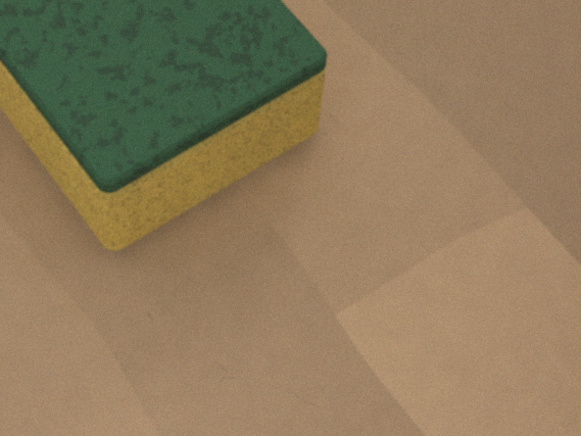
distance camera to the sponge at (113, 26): 40.9 centimetres
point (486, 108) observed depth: 44.7 centimetres
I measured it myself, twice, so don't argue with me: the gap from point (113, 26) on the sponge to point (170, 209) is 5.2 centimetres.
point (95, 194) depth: 39.6 centimetres
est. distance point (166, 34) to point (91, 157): 4.3 centimetres
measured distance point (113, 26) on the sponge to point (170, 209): 5.2 centimetres
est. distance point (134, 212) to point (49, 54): 4.8 centimetres
